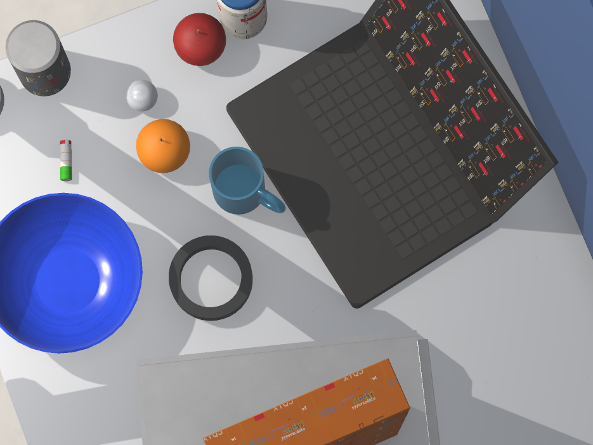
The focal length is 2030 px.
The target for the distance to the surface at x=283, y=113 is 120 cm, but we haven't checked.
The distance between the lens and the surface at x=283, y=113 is 254 cm.
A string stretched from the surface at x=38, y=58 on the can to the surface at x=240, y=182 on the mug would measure 30 cm.
